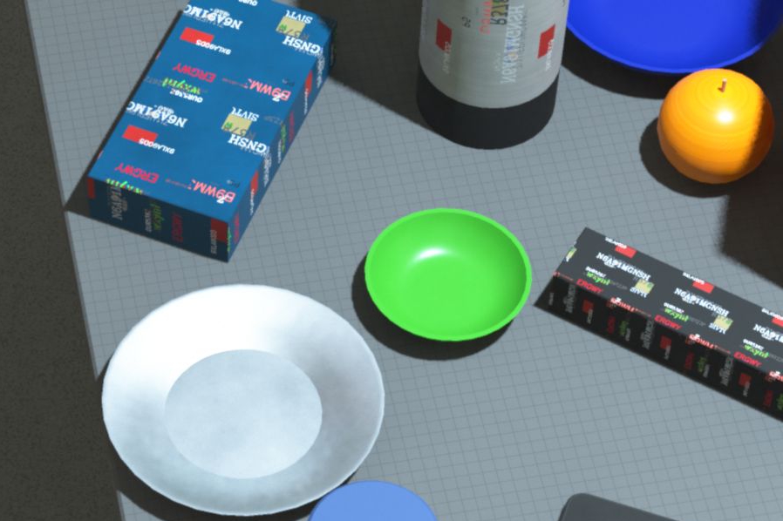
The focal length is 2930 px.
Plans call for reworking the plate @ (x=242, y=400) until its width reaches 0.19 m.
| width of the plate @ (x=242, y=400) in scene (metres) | 0.16 |
